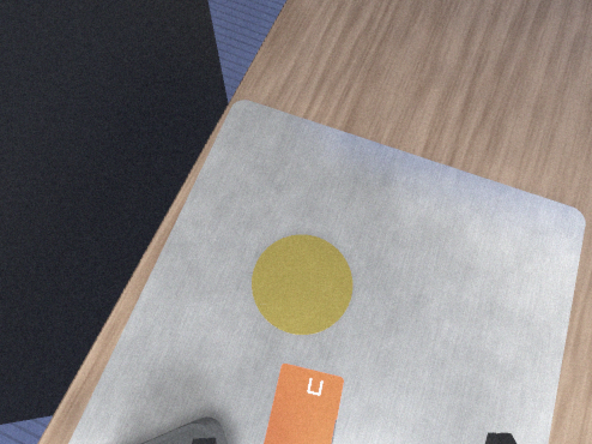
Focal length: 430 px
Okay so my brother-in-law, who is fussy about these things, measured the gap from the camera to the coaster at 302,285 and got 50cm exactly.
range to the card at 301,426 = 45cm.
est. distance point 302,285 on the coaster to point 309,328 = 5cm.
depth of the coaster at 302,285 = 50cm.
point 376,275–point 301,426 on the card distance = 19cm.
